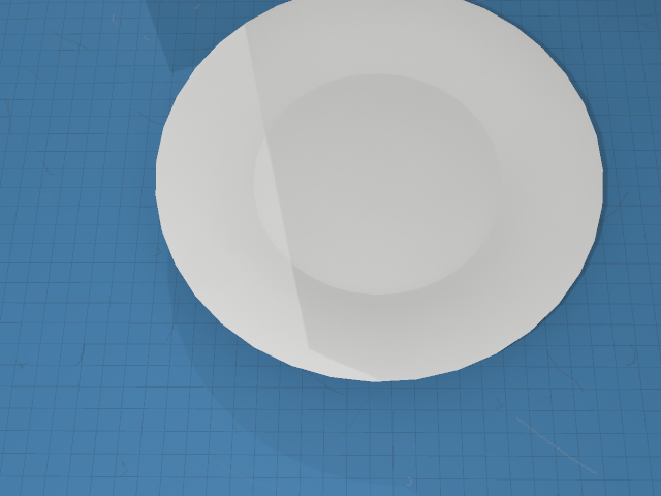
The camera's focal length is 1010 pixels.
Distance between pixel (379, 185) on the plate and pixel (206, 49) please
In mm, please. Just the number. 118
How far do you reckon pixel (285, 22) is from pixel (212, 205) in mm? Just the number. 104
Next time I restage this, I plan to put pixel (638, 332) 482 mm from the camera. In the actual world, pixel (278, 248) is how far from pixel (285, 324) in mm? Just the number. 42
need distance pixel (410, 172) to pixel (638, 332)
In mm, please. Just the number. 127
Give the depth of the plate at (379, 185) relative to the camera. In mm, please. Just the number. 475
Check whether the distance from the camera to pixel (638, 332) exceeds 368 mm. yes
